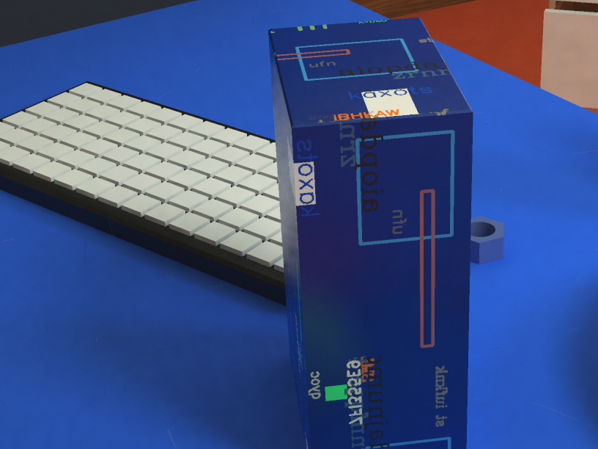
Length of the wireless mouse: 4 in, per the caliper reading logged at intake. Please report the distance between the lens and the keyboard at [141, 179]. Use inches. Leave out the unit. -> 29
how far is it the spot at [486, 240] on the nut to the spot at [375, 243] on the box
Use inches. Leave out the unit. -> 8
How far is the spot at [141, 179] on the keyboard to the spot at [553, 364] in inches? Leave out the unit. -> 11
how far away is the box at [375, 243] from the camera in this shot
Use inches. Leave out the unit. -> 18
